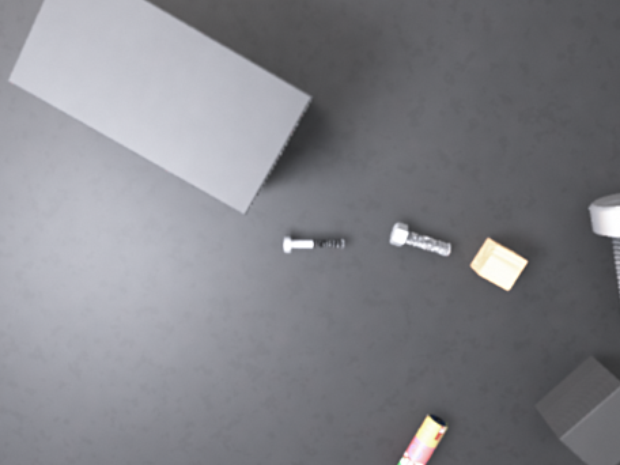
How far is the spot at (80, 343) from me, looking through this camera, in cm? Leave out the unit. 41.7
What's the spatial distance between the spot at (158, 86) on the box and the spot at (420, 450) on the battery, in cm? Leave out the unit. 28.9
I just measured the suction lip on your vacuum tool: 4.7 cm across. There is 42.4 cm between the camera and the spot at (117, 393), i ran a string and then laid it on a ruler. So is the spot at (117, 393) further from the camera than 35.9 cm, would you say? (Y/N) Y.
